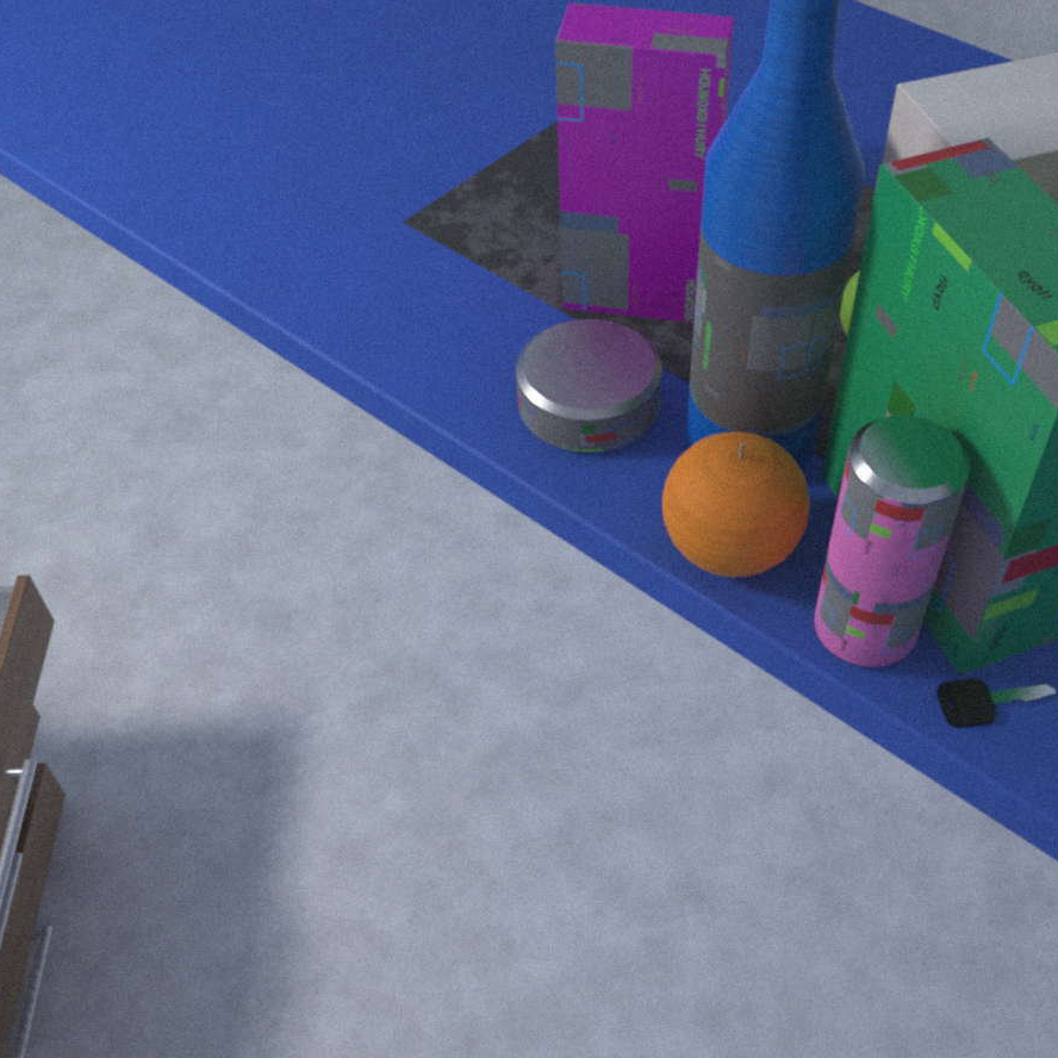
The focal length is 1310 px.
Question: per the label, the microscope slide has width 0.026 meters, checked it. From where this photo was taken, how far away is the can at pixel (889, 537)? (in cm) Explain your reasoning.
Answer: Actual span ≈ 5.1 cm
Endpoints: (834, 524), (942, 558)
Apparent span = √((942 − 834)² + (558 − 524)²) = 113 px
Distance = focal length × actual span ÷ apparent span = 1310 × 5.1 ÷ 113 = 59.1 cm
